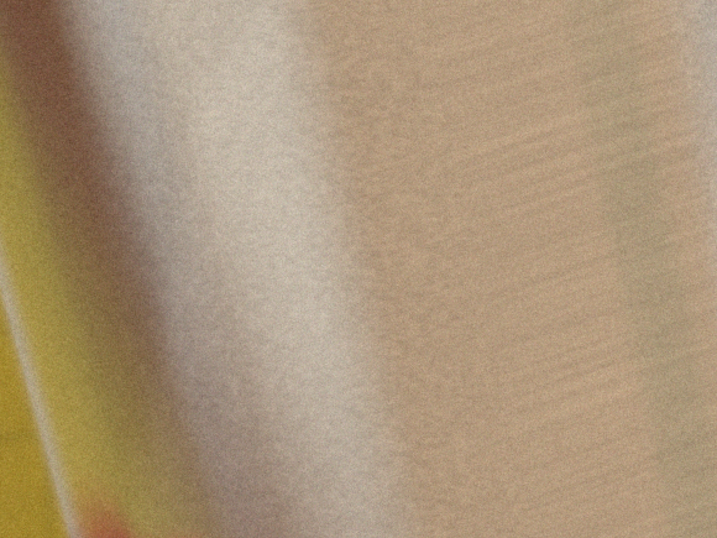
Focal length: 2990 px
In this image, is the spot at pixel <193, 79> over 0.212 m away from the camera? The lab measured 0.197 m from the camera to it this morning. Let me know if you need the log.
No

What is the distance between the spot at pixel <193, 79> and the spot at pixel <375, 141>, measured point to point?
0.013 m

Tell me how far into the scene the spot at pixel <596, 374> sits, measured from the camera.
0.206 m

